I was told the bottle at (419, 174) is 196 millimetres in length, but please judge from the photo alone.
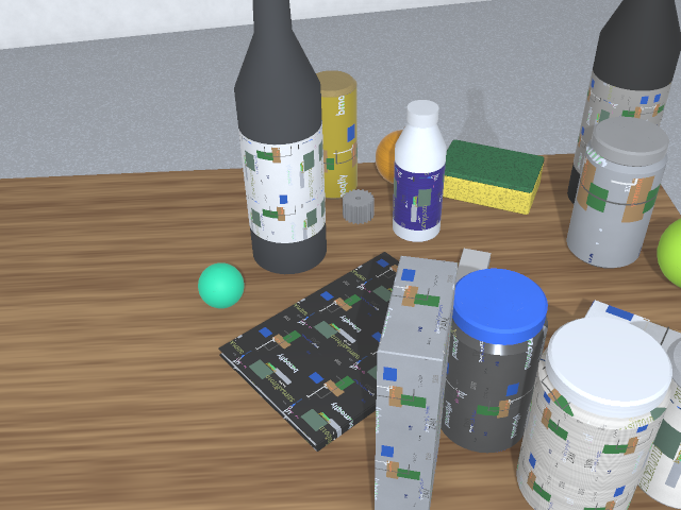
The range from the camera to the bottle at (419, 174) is 761 millimetres.
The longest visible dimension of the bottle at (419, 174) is 148 millimetres.
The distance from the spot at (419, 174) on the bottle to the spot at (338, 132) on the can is 108 millimetres.
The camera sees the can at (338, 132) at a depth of 816 millimetres.
